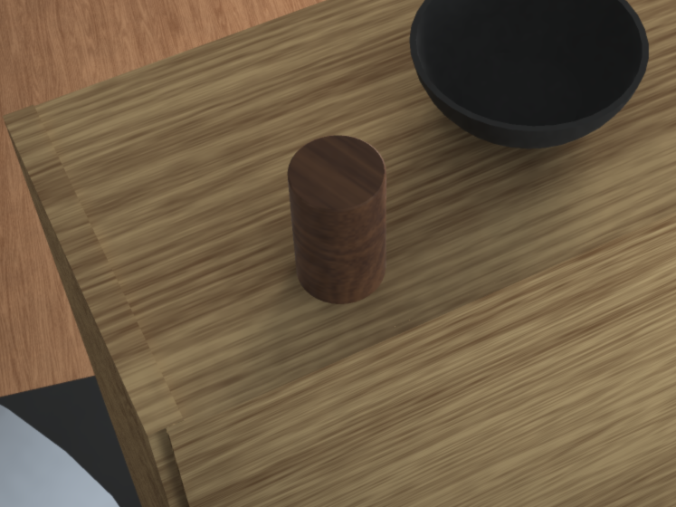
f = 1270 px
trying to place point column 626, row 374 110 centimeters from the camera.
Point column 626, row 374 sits 67.6 centimeters from the camera.
